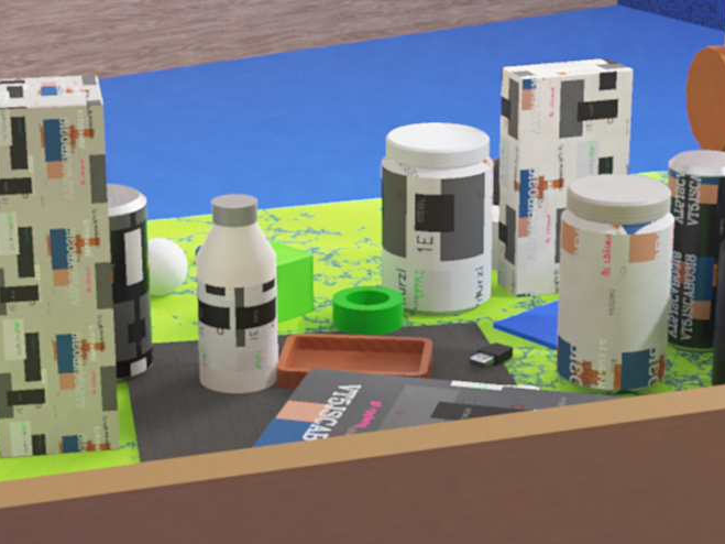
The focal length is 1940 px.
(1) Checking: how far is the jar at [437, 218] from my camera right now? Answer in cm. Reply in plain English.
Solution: Looks like 138.7cm.
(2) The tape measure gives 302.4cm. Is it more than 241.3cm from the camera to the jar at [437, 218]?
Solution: Yep
